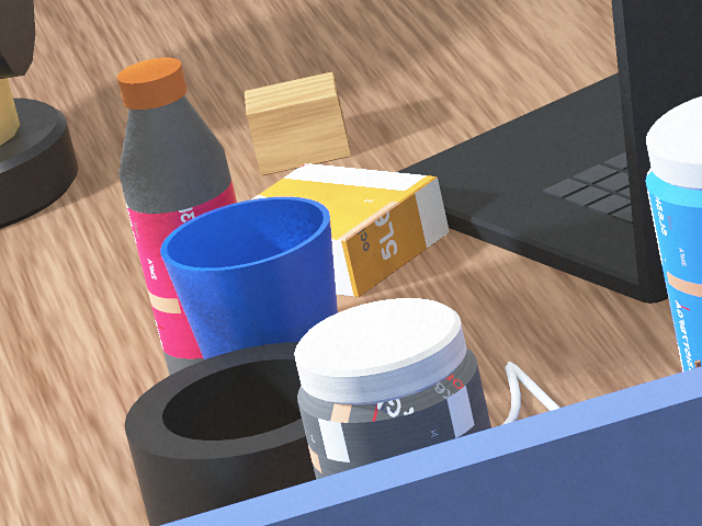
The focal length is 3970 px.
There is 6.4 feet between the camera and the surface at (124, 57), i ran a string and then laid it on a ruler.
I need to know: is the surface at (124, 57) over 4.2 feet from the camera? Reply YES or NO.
YES.
